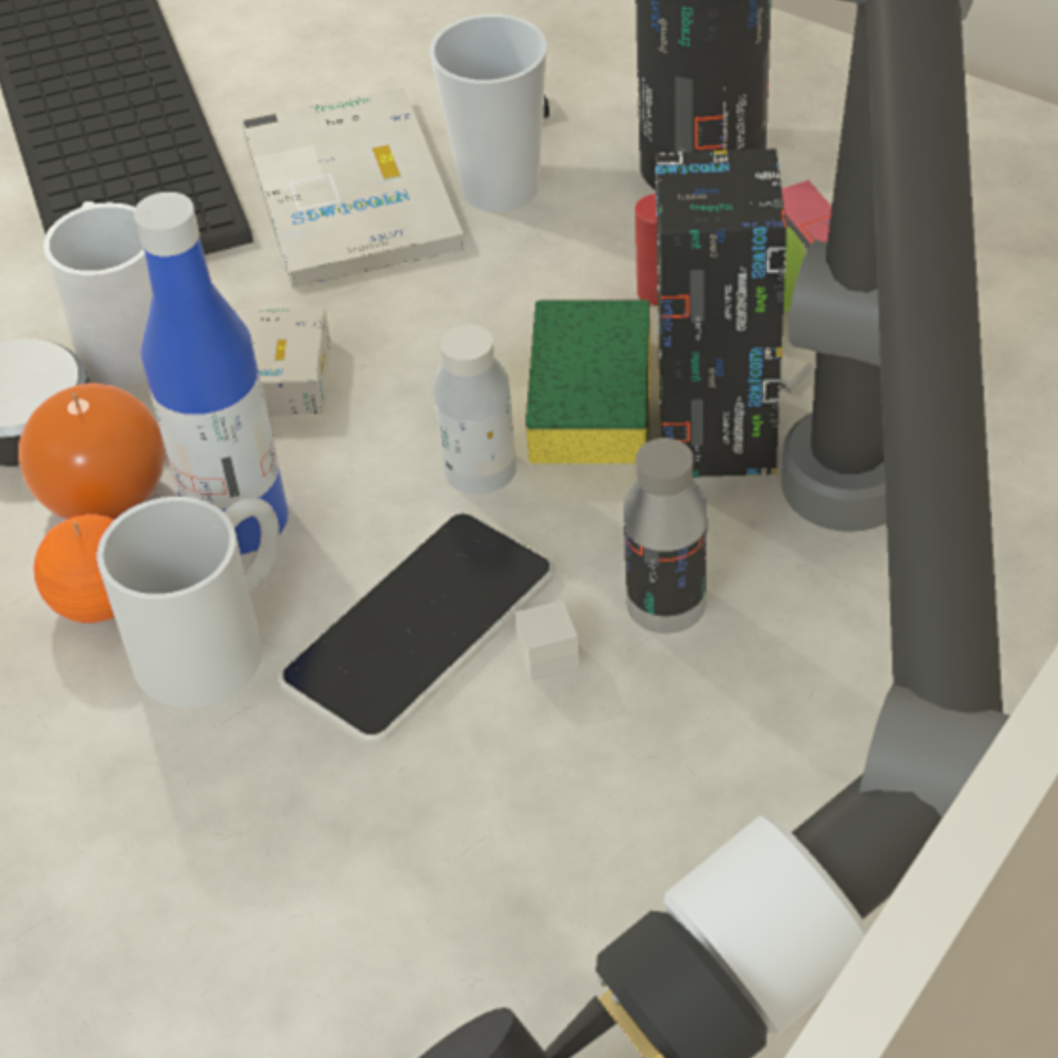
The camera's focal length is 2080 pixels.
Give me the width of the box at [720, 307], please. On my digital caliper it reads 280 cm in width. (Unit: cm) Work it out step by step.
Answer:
280 cm can't be right, so I'll go by the picture.
Depth: about 114.7 cm
Edges: (657, 314), (782, 312)
Size in the image = sqrt((782 - 657)^2 + (314 - 312)^2) = 125 px
Real size = depth * size in the image / focal length = 114.7 * 125 / 2080 = 6.9 cm
